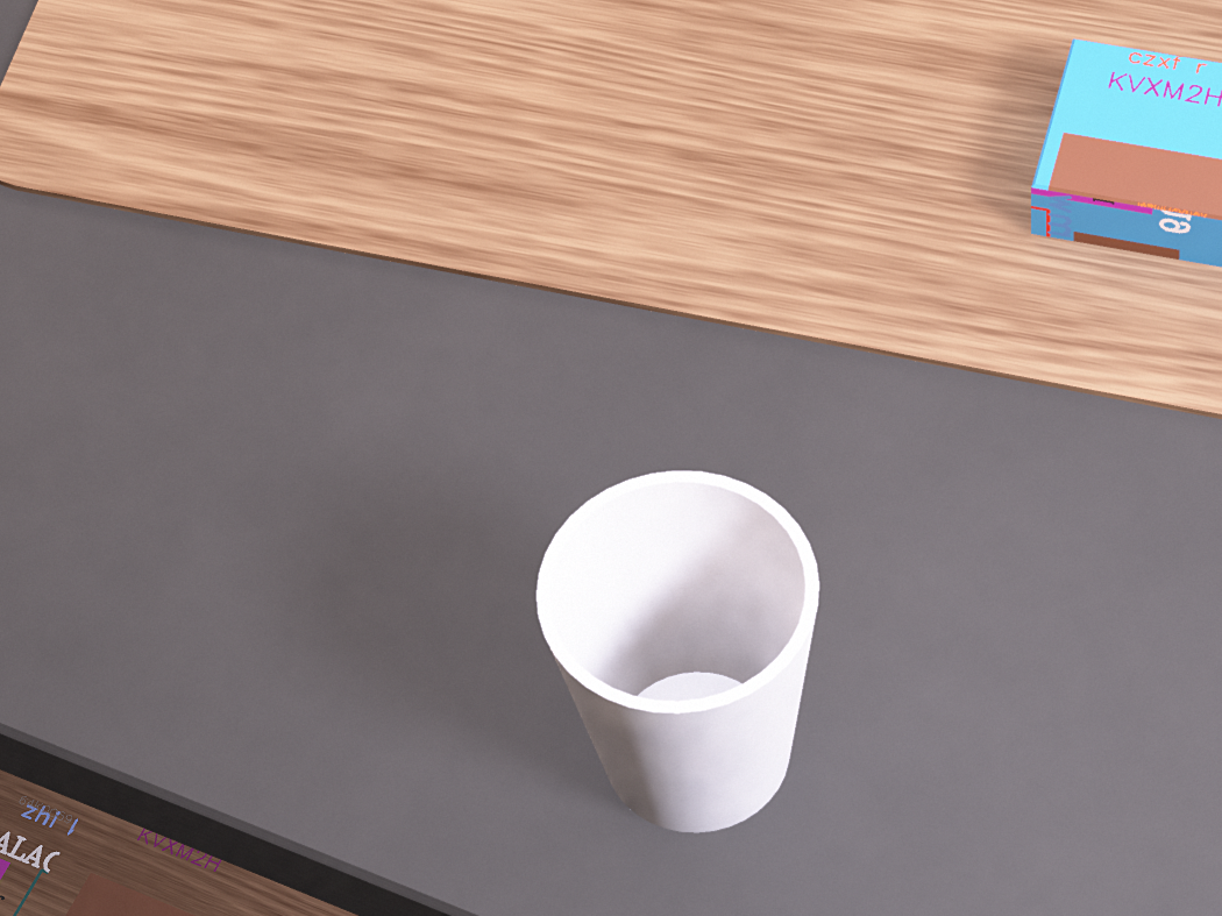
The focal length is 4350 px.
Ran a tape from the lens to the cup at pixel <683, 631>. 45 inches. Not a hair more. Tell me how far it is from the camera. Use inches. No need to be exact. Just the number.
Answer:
45
